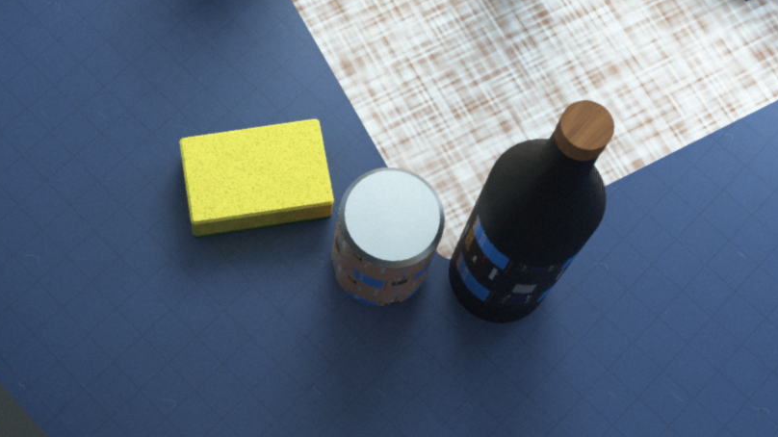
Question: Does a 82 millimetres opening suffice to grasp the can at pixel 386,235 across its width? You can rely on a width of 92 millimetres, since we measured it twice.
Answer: No.

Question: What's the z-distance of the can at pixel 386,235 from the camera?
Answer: 1204 millimetres from the camera.

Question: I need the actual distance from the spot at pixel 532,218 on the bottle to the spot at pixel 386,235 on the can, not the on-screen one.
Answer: I get 170 millimetres.

